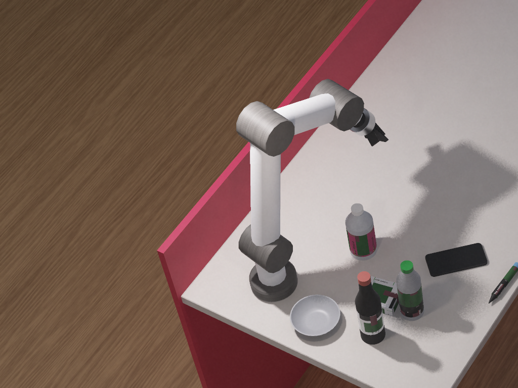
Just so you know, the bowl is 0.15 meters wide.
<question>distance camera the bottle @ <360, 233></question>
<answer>About 4.3 meters</answer>
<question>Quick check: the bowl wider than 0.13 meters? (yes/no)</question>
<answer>Yes</answer>
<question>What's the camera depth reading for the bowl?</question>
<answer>About 4.28 meters</answer>
